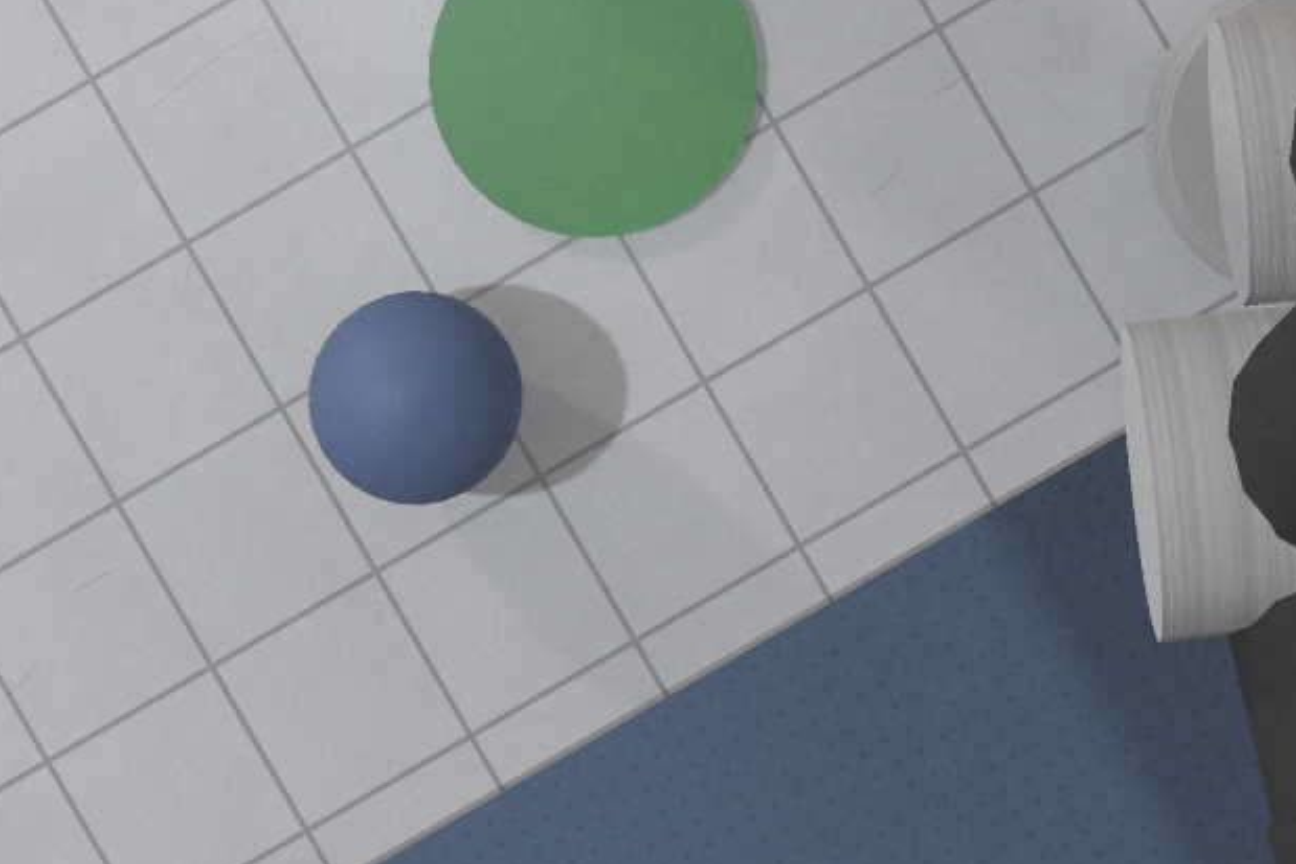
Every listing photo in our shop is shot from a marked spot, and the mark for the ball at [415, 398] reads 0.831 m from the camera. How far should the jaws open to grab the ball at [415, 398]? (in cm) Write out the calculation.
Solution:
Depth ≈ 83.1 cm (your figure)
Edge pixels: (308, 397), (522, 397)
Size in pixels = 522 − 308 = 214 px
Focal length ≈ 4090 px
Real size = depth × size in pixels / focal length = 83.1 × 214 / 4090 = 4.3 cm
